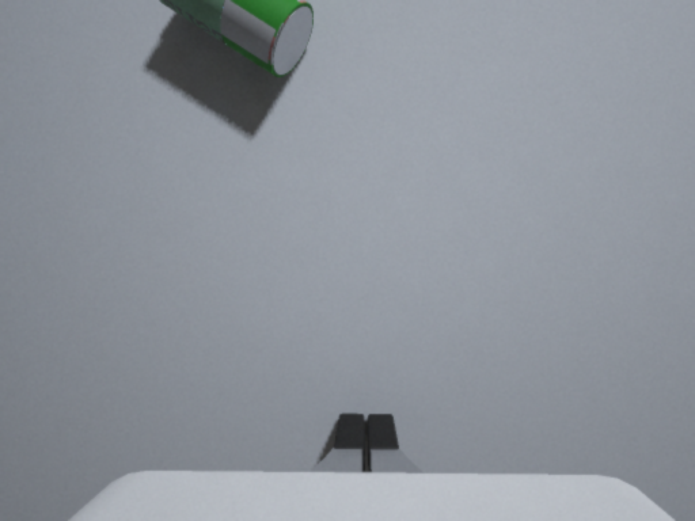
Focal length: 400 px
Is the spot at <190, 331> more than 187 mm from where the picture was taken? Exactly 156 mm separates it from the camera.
Nope
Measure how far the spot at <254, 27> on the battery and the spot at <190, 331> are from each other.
111 mm
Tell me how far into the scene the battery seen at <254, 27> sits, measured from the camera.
131 mm
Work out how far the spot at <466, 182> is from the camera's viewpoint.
151 mm
